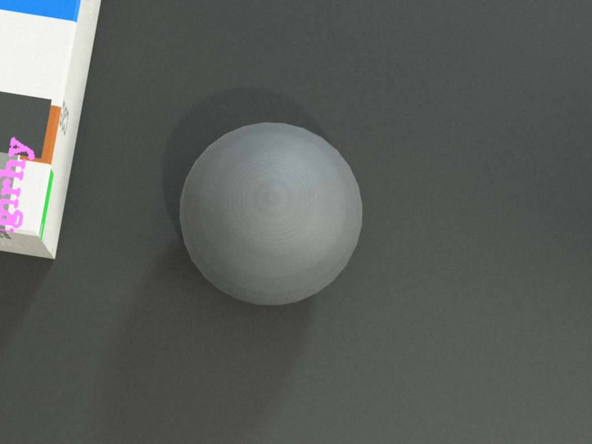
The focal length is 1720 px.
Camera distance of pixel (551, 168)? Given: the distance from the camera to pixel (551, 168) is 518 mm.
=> The camera is 518 mm from pixel (551, 168).
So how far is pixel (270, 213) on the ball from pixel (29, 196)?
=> I get 65 mm.
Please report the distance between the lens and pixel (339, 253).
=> That's 473 mm.
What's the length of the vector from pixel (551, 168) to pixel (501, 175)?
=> Straight line: 15 mm.
